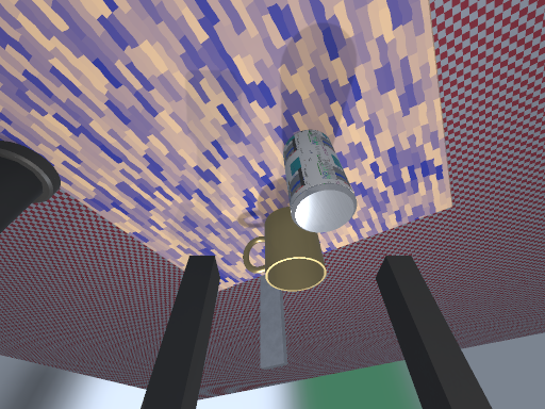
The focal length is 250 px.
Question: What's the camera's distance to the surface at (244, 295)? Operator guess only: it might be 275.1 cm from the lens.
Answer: 226 cm

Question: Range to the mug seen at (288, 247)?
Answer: 33.9 cm

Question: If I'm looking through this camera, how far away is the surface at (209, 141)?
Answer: 31.9 cm

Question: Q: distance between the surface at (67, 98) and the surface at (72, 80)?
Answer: 2.5 cm

